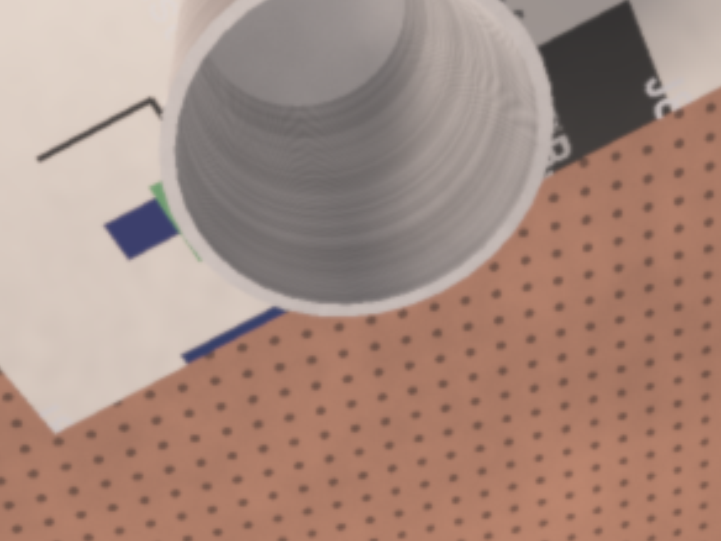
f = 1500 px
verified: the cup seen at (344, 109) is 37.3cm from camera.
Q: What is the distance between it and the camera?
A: 37.3cm.
